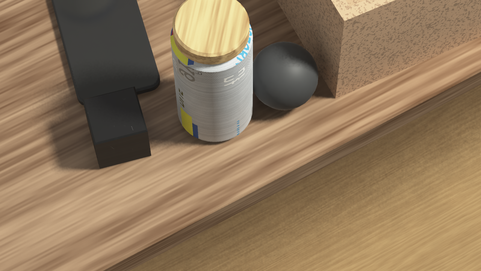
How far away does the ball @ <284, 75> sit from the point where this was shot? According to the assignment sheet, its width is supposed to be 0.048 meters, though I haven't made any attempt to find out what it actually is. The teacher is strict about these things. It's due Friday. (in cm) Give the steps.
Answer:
True size ≈ 5.5 cm
Opposite edges: (253, 75), (318, 75)
Size in pixels = 318 − 253 = 65 px
Focal length ≈ 1280 px
Depth = focal length × true size / size in pixels = 1280 × 5.5 / 65 = 108.3 cm
